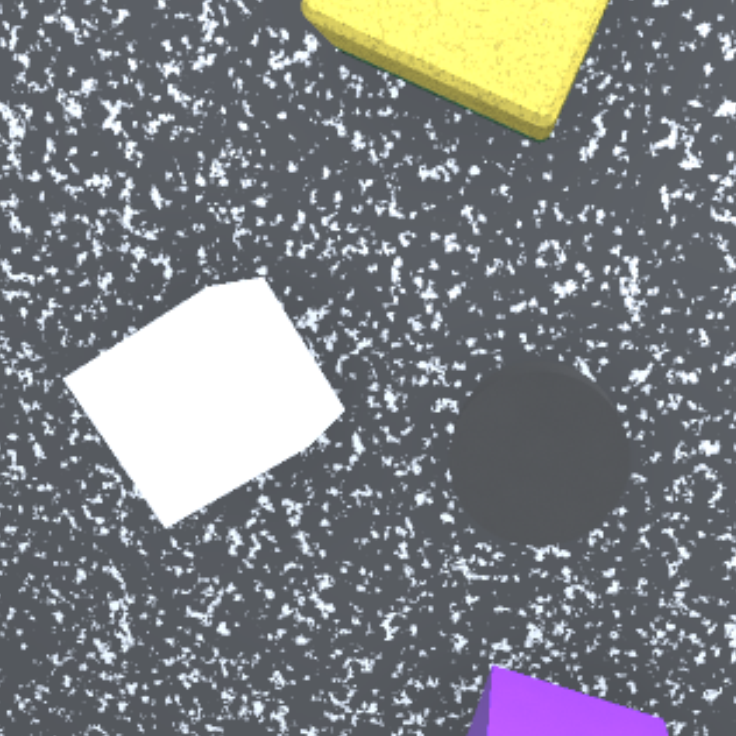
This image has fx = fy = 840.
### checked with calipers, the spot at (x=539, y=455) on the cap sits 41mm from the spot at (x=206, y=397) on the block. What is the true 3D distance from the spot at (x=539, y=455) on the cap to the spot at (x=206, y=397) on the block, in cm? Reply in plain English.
No need to estimate: it's 4.1 cm.

